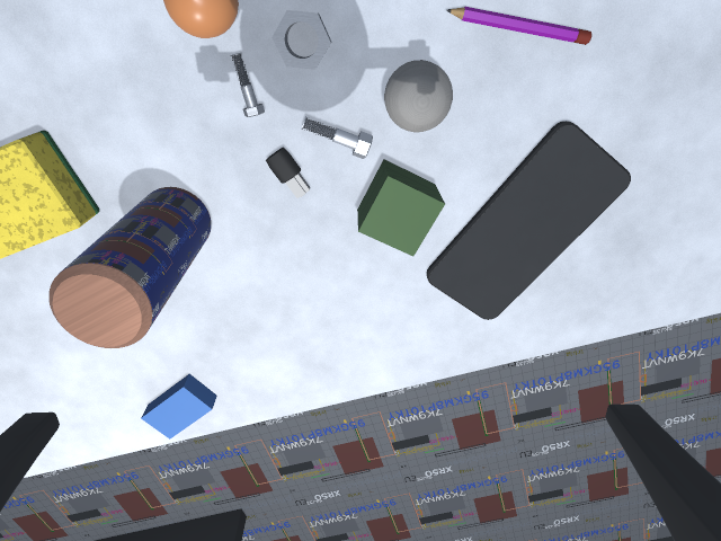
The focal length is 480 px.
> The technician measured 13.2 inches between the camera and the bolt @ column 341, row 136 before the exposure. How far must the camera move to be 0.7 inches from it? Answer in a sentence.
Going by the figure you gave, it's 12.5 inches.
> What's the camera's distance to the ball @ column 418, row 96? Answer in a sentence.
That's 11.6 inches.
